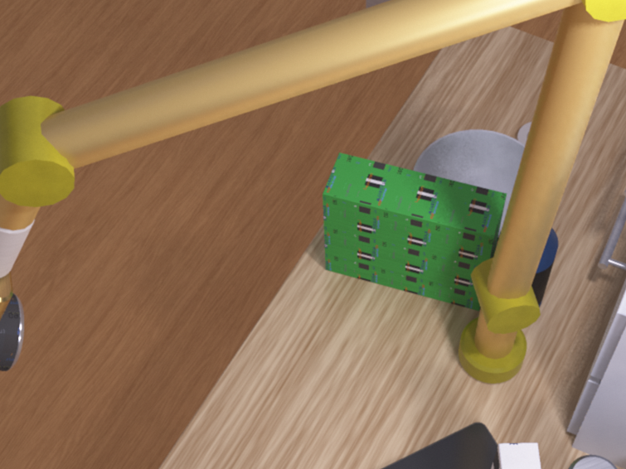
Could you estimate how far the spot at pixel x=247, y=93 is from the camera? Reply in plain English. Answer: Looks like 77.9 cm.
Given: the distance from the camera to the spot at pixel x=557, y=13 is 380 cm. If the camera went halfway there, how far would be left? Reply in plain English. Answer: That comes to 190 cm.
